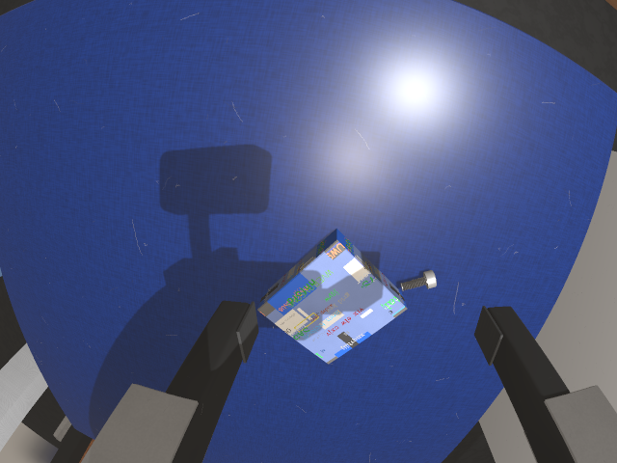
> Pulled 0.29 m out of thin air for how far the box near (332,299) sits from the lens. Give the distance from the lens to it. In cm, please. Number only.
23.3
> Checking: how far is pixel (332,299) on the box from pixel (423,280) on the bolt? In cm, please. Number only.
8
